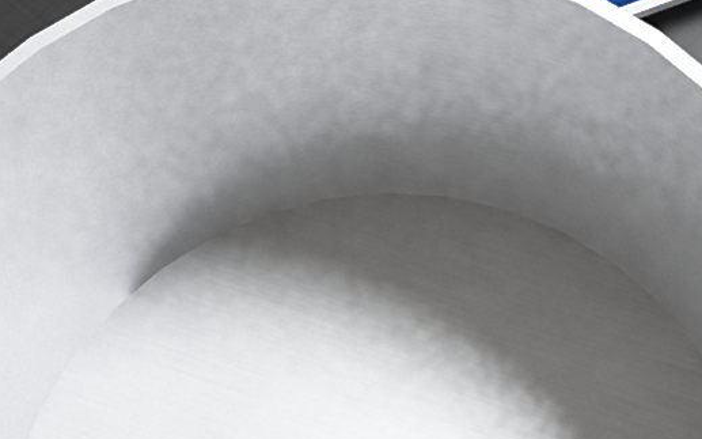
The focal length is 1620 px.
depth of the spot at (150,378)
360 millimetres
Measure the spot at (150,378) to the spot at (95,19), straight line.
97 millimetres
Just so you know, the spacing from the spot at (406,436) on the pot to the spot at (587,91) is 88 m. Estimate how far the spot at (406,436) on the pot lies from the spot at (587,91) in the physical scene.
About 88 millimetres, going by the photo. Is 88 m a typo?
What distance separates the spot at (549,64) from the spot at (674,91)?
31 millimetres
